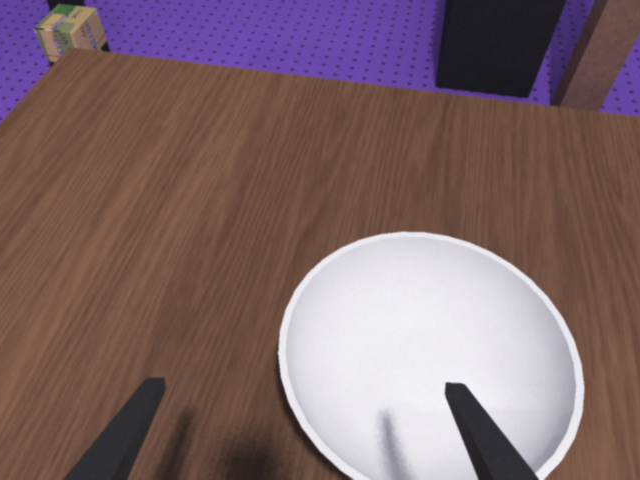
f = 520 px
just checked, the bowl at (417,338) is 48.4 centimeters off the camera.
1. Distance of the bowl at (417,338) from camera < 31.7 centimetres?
nope
